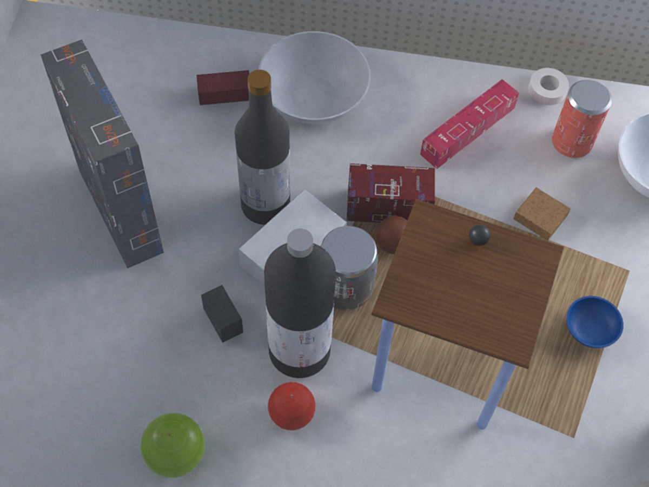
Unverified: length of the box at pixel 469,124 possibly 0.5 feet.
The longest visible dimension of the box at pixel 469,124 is 0.6 feet.
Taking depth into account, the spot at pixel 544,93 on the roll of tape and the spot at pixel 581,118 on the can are 0.5 feet apart.
